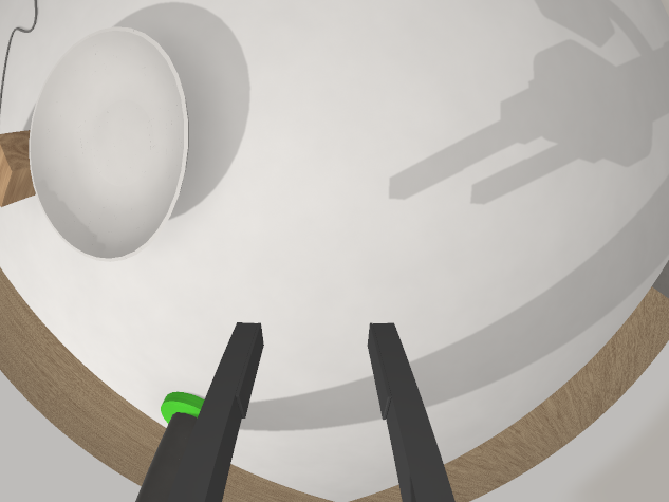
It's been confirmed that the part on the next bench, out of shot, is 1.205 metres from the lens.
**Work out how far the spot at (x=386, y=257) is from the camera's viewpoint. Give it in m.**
approximately 0.233 metres

